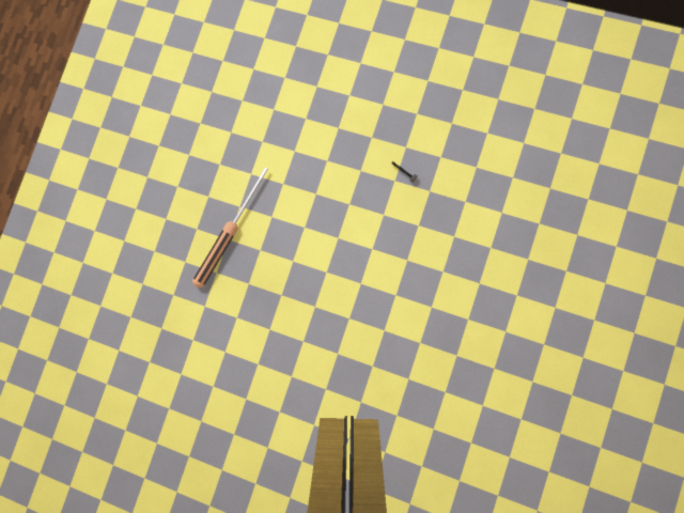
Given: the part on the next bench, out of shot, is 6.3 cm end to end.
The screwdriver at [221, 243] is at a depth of 40.4 cm.
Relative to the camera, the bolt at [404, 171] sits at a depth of 39.9 cm.
